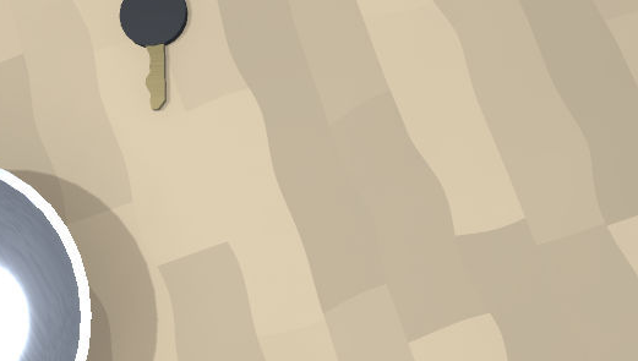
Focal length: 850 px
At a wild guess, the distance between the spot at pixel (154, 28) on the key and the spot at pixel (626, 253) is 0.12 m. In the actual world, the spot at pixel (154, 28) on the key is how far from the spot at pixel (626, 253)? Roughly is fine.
0.16 m
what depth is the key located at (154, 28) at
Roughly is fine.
0.28 m
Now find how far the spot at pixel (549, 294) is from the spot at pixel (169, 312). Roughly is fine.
0.12 m
